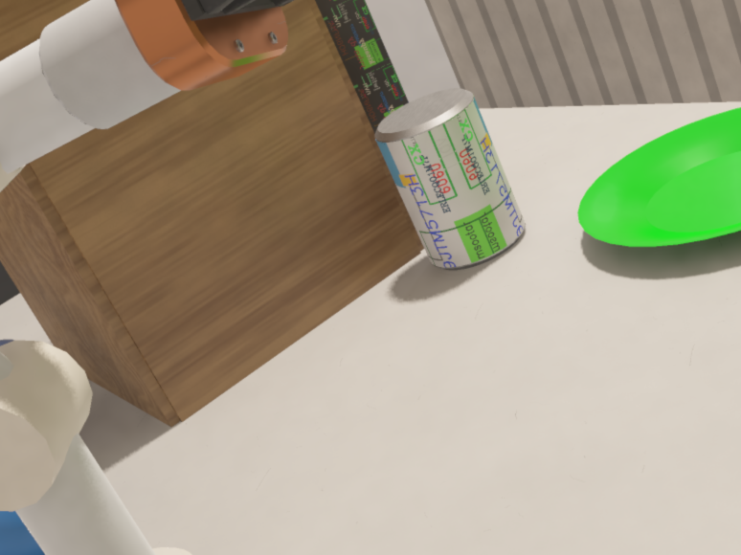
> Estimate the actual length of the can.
Approximately 4.9 in.
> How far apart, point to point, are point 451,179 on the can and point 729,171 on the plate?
Approximately 7.3 in.
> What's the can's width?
Approximately 2.8 in.
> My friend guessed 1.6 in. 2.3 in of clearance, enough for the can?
No.
